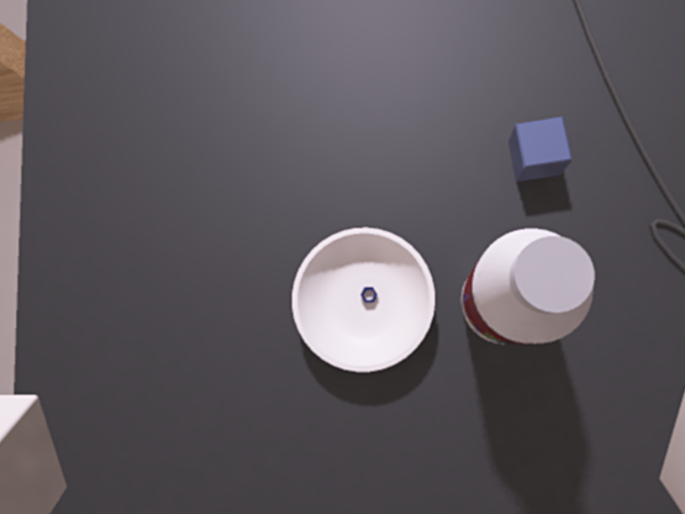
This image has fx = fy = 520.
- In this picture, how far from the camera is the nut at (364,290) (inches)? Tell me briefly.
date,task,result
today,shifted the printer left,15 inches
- The camera depth at the nut at (364,290) is 12.8 inches.
